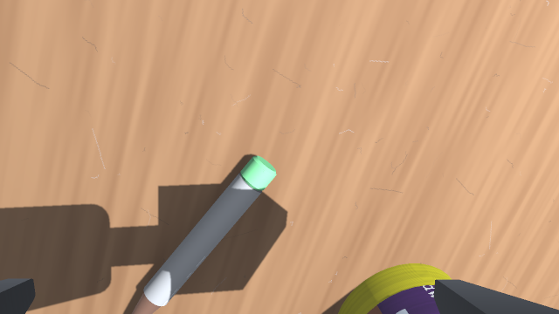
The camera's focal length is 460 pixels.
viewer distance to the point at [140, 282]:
17.3 centimeters
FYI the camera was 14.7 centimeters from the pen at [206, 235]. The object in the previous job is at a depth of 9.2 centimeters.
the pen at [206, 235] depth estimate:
14.7 centimeters
